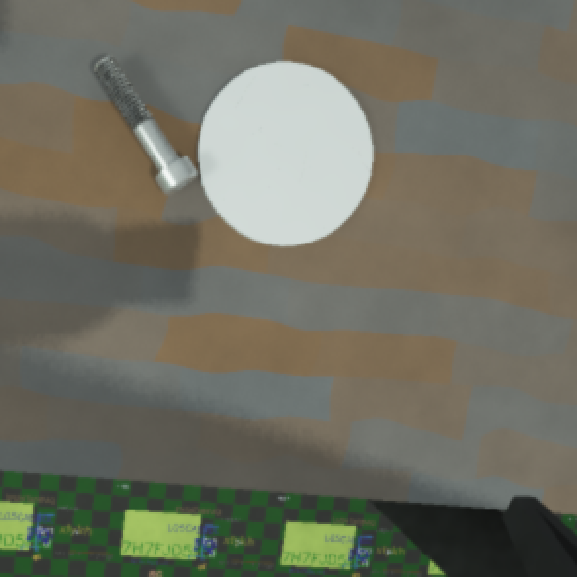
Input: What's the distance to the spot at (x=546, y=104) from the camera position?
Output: 30.7 centimeters
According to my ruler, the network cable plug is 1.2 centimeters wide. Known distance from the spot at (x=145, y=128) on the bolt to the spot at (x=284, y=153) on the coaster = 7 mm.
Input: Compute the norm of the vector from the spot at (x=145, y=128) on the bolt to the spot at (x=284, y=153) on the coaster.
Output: That 7 mm doesn't fit this picture. I'd estimate 7 centimeters.
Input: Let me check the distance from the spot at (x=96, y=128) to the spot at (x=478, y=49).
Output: 20.1 centimeters
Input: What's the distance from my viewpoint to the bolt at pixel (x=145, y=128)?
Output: 23.3 centimeters
